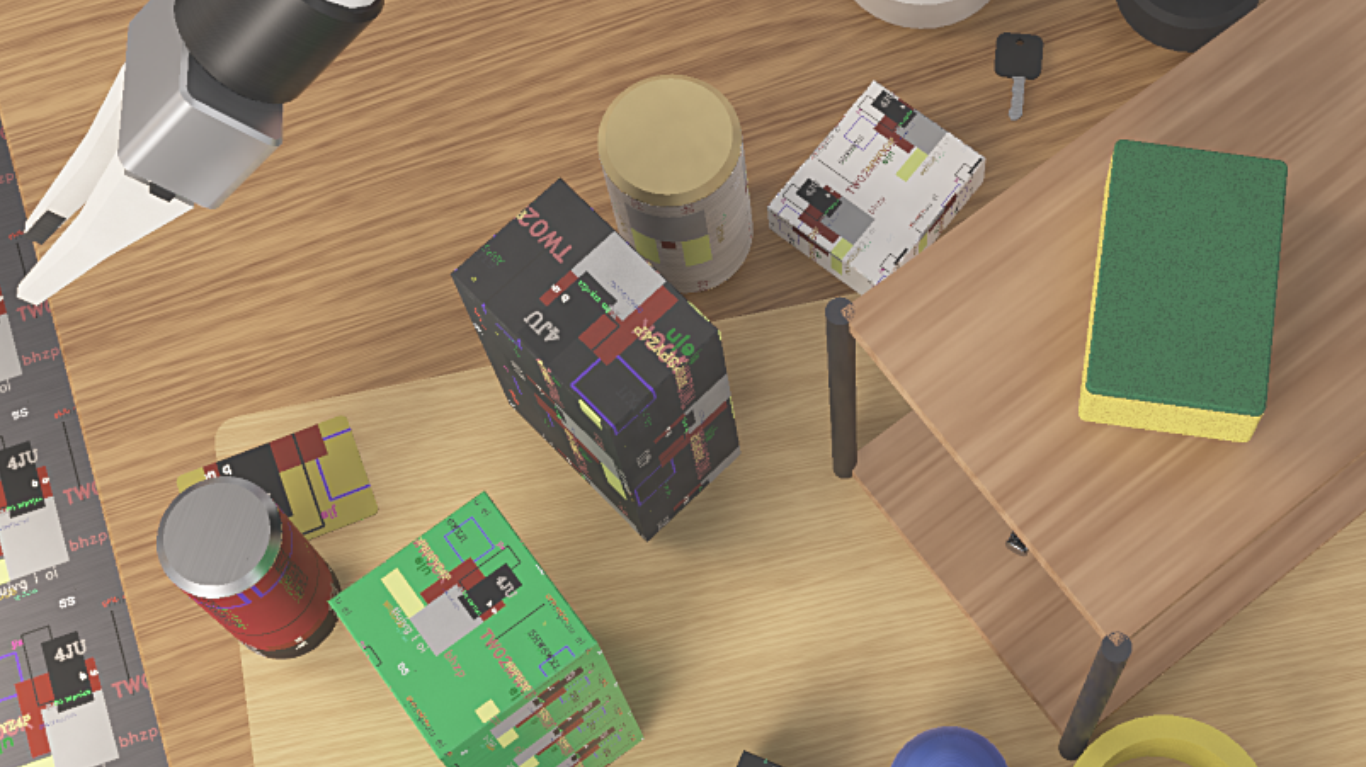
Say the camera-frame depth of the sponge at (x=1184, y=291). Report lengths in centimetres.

~93.1 cm.

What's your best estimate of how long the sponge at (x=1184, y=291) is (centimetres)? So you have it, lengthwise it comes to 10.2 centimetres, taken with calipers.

10.2 cm.

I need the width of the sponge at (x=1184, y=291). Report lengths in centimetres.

~6.4 cm.

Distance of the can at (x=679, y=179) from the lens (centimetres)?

~100.1 cm.

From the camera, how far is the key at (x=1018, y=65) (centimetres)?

~114.1 cm.

